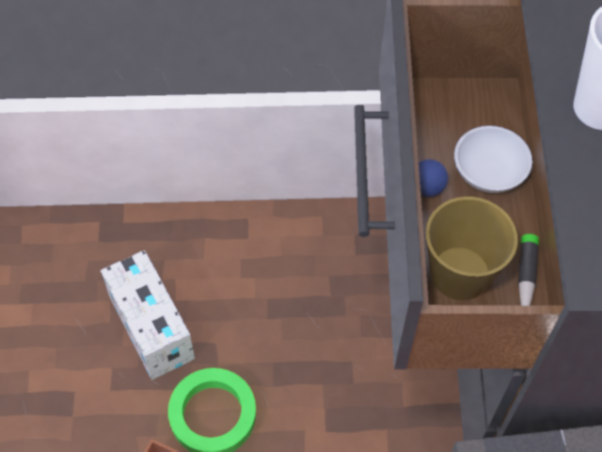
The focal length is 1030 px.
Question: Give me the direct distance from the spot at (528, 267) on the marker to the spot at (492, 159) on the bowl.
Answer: I get 5.6 inches.

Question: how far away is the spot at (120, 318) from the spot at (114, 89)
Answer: Around 41.8 inches.

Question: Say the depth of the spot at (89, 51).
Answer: About 94.7 inches from the camera.

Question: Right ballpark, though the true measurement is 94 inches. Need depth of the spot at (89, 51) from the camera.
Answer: That's given as 94 inches.

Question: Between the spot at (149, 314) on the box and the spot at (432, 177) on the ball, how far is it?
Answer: 17.3 inches

